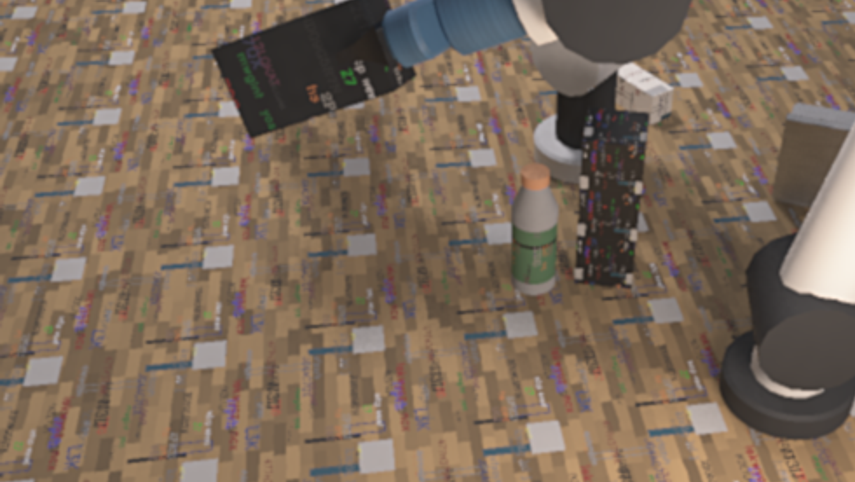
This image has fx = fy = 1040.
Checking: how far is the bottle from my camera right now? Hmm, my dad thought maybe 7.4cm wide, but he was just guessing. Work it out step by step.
Physical size ≈ 4.8 cm
Endpoints: (512, 229), (557, 229)
Size in pixels = 557 - 512 = 45 px
Depth = focal length × physical size / size in pixels = 1040 × 4.8 / 45 = 110.9 cm
